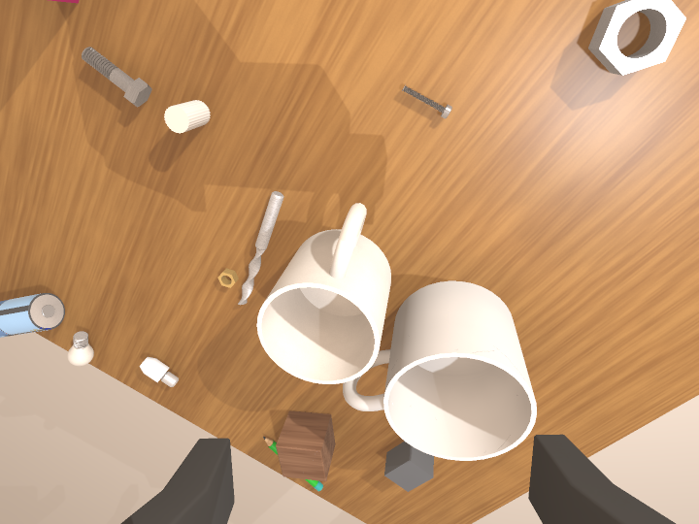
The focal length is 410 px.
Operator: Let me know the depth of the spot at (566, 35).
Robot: Depth: 21.9 centimetres.
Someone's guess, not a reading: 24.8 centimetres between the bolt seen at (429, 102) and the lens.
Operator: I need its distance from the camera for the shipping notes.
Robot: About 24.2 centimetres.
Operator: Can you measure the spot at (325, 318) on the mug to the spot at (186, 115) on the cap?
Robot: It's about 17 centimetres.
